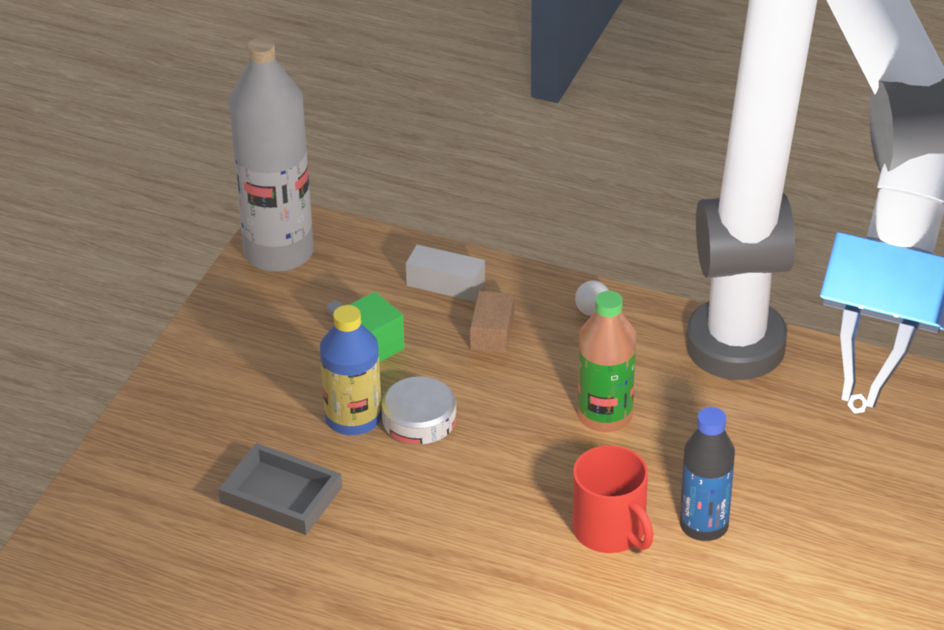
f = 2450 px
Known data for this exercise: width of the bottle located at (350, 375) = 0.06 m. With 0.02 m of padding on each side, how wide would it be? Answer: 0.1 m.
